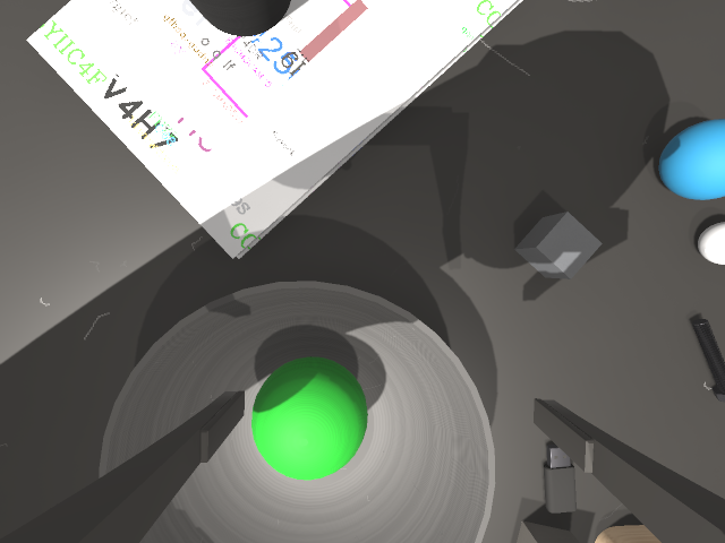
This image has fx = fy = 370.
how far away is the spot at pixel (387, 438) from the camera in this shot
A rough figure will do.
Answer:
22 centimeters
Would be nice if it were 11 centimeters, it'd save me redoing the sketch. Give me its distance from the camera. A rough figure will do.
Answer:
22 centimeters
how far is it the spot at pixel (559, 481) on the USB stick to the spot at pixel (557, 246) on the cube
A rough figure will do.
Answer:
14 centimeters
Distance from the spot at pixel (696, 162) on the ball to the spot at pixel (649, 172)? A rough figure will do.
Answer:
3 centimeters
